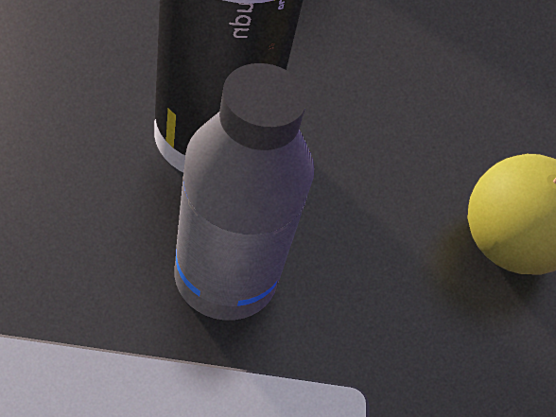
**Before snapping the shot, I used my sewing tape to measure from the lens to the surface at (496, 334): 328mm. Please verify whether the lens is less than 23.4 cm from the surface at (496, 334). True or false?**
false

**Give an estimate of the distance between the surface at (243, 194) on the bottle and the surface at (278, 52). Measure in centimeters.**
It comes to 7.7 cm.

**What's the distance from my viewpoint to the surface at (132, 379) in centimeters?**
Depth: 28 cm.

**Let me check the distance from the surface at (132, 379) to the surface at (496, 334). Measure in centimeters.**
Straight line: 15.6 cm.

